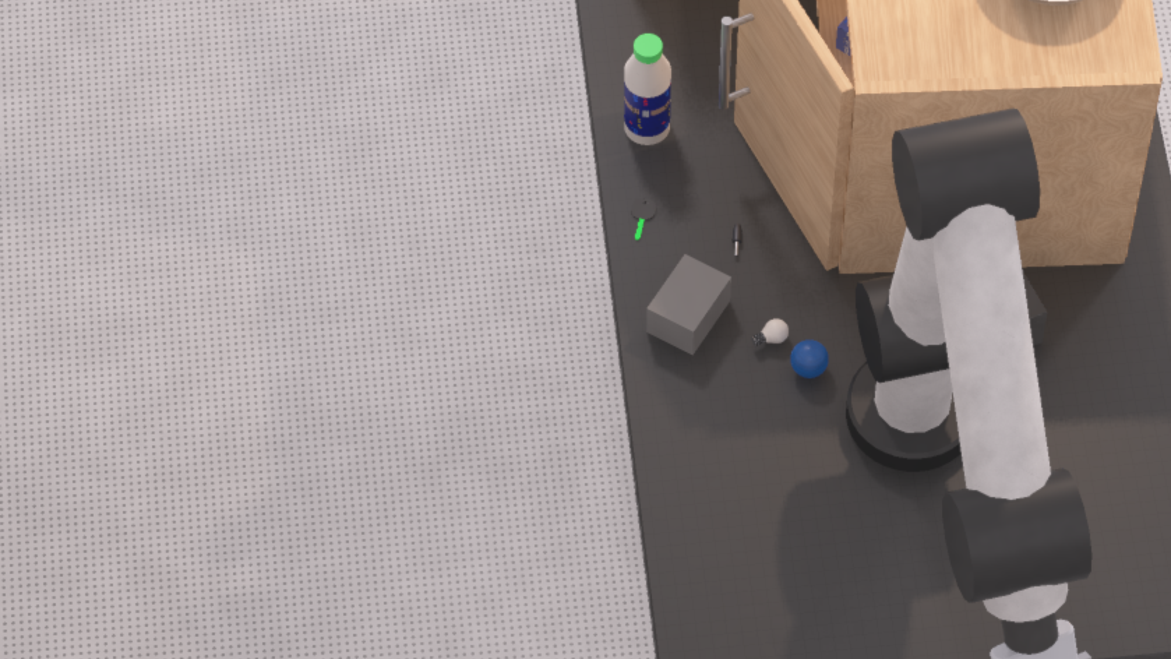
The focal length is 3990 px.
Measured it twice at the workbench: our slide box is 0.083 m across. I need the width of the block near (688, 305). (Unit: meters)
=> 0.07 m
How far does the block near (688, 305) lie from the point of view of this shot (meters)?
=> 4.15 m
